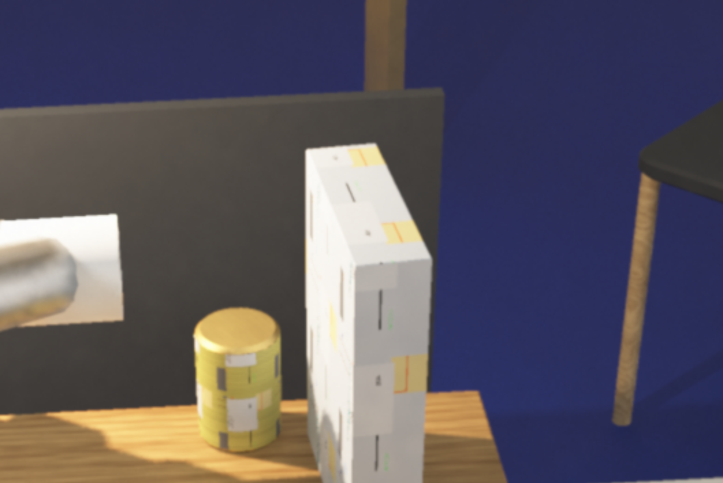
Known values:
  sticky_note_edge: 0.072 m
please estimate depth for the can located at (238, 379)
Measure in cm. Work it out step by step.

Actual size ≈ 12.7 cm
Edge pixels: (237, 308), (239, 452)
Apparent size = sqrt((239 - 237)^2 + (452 - 308)^2) = 144 px
Focal length ≈ 1740 px
Distance from the camera = focal length * actual size / apparent size = 1740 * 12.7 / 144 = 153.5 cm
